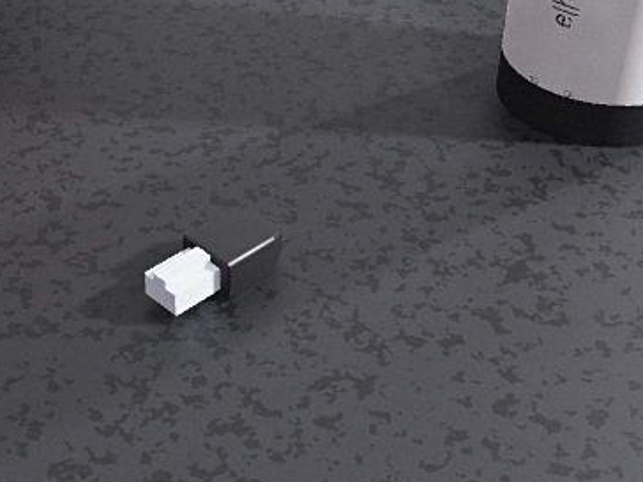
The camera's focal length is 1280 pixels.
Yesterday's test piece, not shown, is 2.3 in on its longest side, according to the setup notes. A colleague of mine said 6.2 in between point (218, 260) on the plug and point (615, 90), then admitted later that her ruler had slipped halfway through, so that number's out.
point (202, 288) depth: 12.5 in
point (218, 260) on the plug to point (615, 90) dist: 5.2 in
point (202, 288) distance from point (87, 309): 1.2 in
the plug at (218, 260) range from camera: 12.6 in
